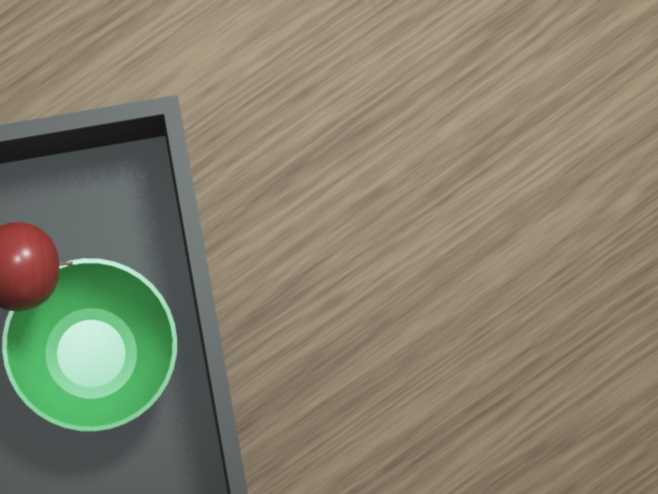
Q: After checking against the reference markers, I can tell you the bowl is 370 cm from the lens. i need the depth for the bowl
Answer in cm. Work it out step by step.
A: Depth = 370.0 cm (given)
Answer: 370.0 cm
